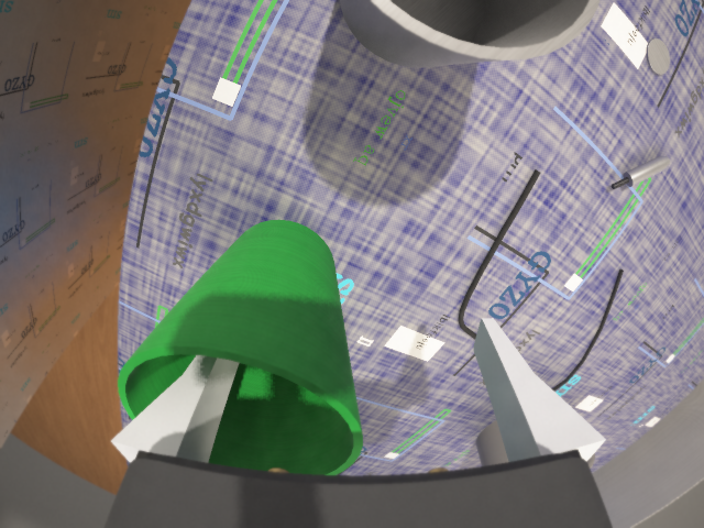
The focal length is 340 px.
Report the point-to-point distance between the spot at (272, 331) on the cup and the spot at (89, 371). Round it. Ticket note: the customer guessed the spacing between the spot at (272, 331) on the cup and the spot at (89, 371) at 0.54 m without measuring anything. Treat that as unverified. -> 1.91 m.
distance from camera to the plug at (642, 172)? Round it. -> 0.15 m.
